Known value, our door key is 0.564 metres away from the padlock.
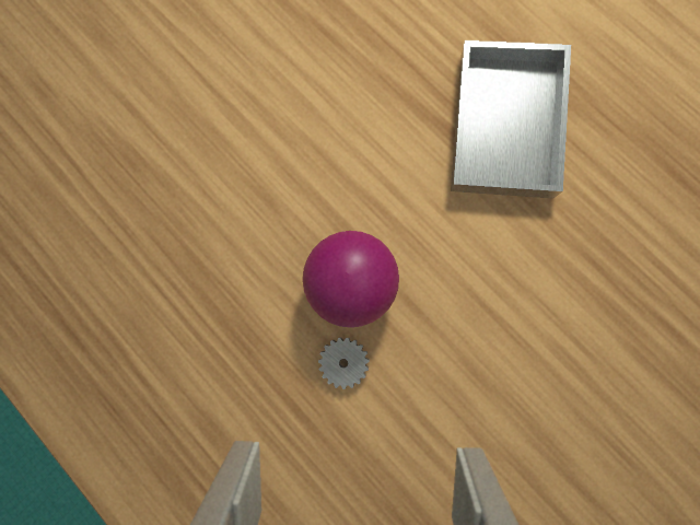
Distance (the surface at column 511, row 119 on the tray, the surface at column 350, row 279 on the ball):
0.154 metres
